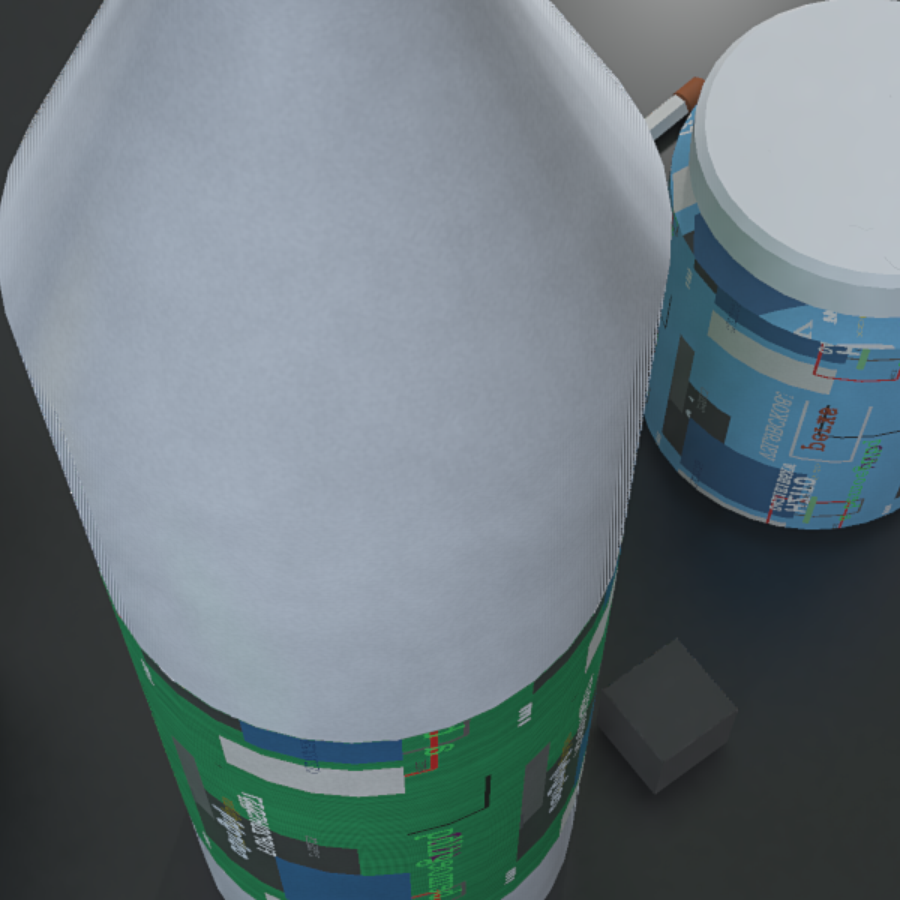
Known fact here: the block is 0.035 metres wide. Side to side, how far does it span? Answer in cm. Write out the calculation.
Real size ≈ 3.5 cm (given)
So the width is 3.5 cm.
